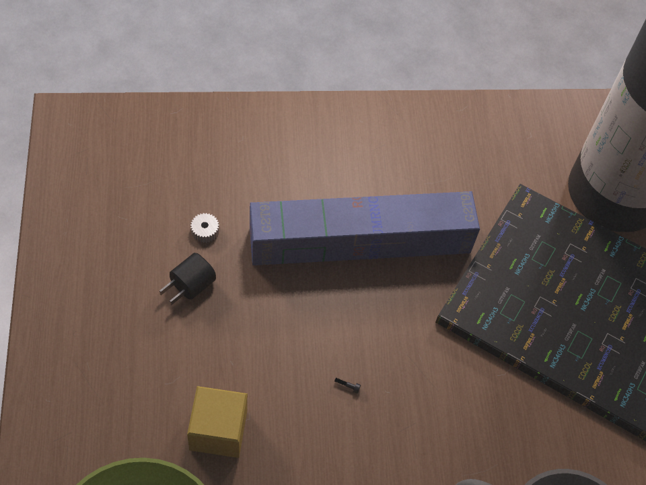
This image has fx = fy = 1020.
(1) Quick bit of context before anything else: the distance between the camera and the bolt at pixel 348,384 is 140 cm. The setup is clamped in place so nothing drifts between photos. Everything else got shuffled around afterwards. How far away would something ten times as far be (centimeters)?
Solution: 1400
